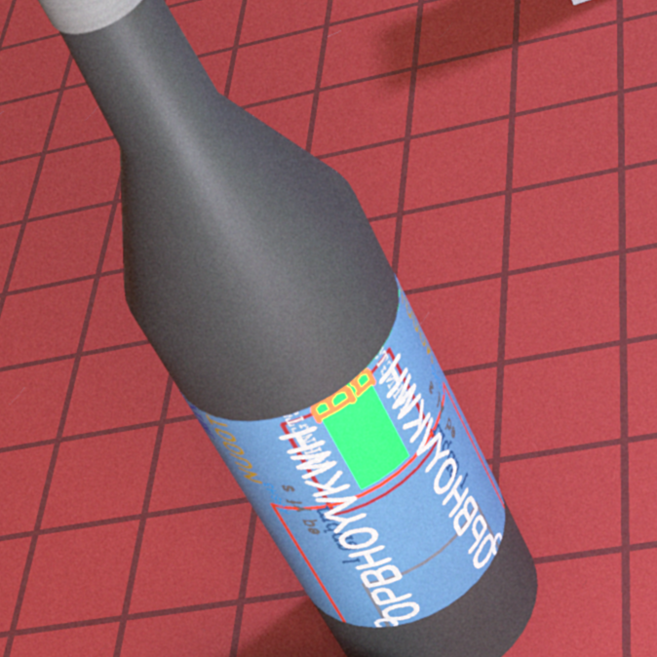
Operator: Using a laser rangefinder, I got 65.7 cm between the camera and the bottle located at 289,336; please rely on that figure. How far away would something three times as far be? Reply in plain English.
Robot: Going by the figure you gave, it's 197.1 cm.
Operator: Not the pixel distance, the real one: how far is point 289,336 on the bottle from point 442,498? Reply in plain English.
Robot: Straight line: 11.2 cm.
